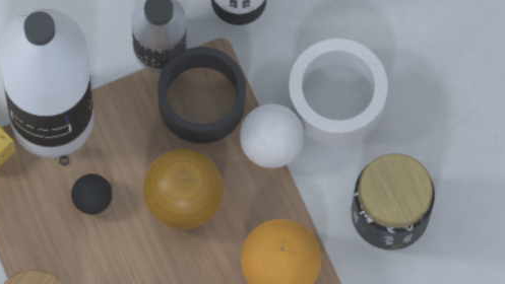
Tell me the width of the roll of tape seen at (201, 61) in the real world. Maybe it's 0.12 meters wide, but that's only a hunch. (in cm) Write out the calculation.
Depth ≈ 332.1 cm
Opposite edges: (158, 95), (245, 95)
Size in the image = 245 - 158 = 87 px
Focal length ≈ 3200 px
True size = depth * size in the image / focal length = 332.1 * 87 / 3200 = 9.0 cm
